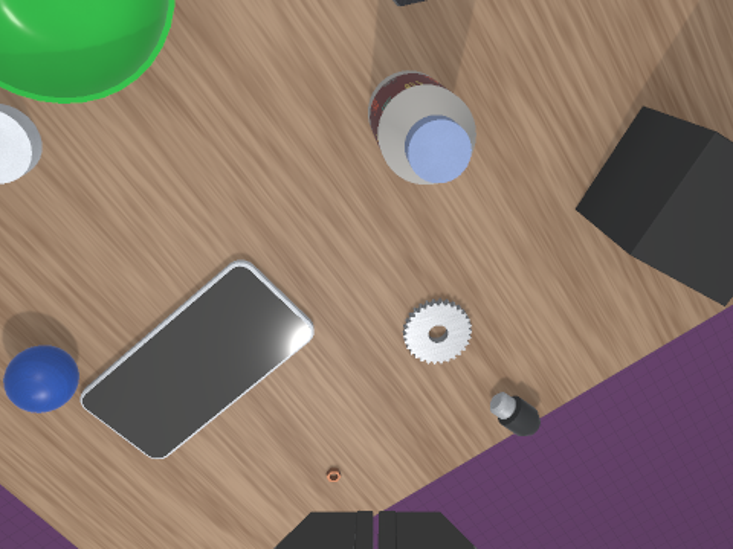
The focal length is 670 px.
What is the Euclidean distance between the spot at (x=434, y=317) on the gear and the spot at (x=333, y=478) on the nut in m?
0.154 meters
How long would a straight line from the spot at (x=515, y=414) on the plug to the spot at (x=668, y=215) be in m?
0.191 meters
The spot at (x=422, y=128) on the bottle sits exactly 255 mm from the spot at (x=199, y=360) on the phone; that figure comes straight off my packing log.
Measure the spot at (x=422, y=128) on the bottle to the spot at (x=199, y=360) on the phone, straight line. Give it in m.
0.255 meters
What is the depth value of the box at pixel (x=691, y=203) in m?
0.378 meters
